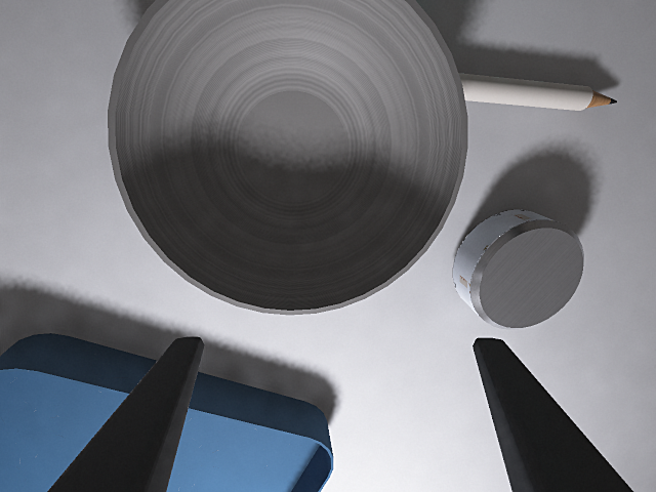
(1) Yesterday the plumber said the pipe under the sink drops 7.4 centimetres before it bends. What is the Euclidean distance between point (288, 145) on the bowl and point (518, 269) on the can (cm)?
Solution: 17.3 centimetres
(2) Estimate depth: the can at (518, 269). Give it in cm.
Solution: 24.1 centimetres
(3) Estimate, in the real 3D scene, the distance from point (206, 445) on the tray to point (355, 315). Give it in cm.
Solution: 16.9 centimetres
